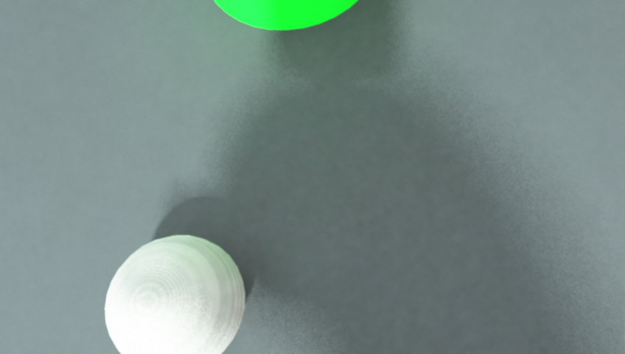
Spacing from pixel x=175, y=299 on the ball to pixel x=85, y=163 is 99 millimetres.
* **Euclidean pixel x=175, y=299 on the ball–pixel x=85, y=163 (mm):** 99
